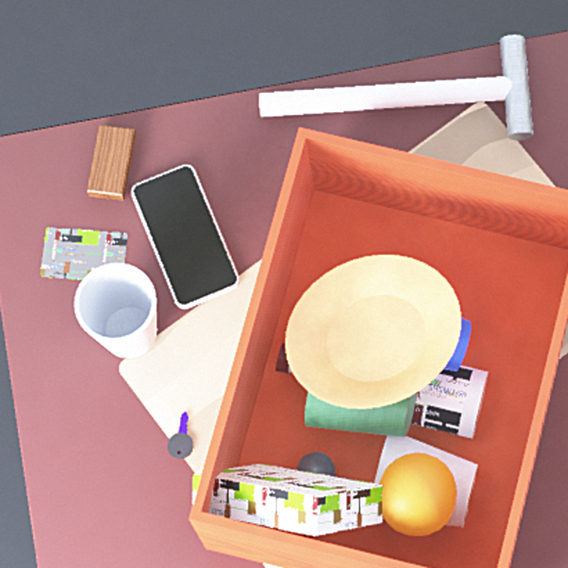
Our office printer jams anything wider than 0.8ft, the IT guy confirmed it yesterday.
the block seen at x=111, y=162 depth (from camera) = 8.2ft
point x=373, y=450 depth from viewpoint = 7.9ft
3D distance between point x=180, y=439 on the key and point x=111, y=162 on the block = 1ft
